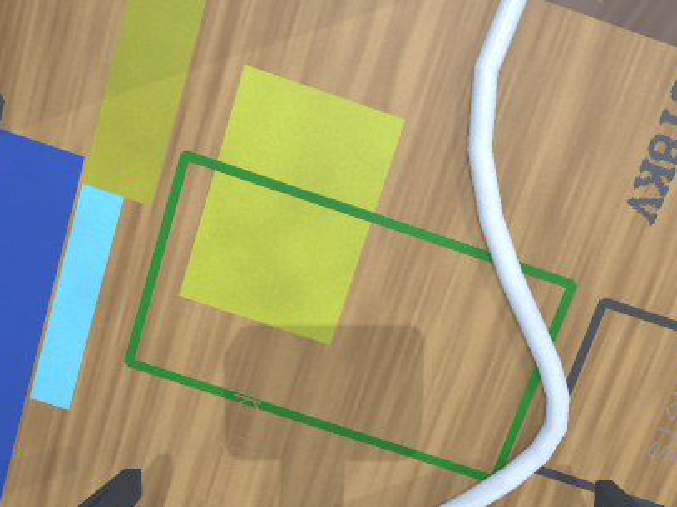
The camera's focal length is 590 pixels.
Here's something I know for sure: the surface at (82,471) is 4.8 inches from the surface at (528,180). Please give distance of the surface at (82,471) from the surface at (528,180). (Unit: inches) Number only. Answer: 4.8
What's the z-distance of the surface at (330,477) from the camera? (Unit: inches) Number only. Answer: 5.5
